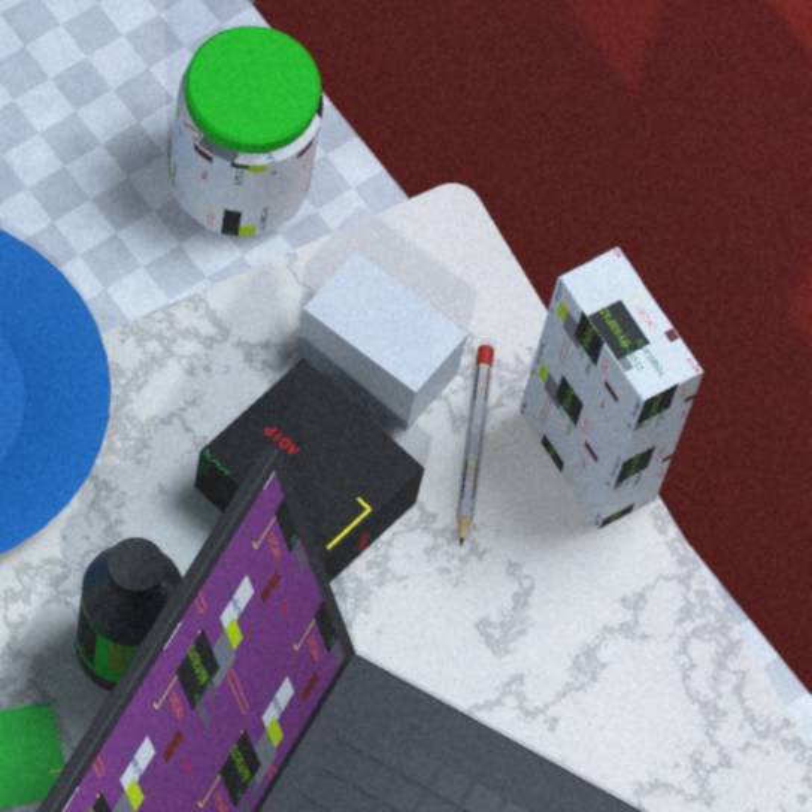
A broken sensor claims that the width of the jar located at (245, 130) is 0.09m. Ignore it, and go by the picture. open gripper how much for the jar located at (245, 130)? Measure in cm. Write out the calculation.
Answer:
Distance from the camera ≈ 253.5 cm
Edge pixels: (175, 120), (317, 141)
Size in pixels = √((317 - 175)² + (141 - 120)²) = 144 px
Focal length ≈ 4640 px
Real size = distance from the camera · size in pixels / focal length = 253.5 · 144 / 4640 = 7.9 cm
